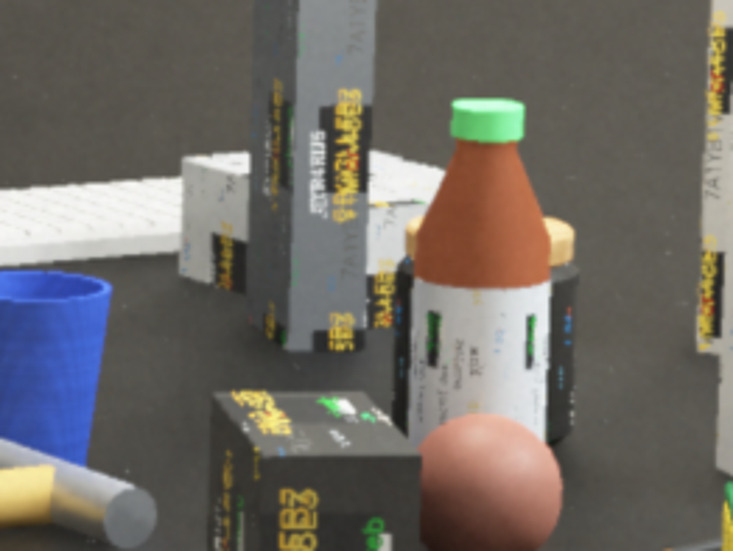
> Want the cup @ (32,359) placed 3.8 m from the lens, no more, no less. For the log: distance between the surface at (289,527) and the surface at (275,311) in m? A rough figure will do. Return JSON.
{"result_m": 0.6}
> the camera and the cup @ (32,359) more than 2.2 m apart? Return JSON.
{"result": true}
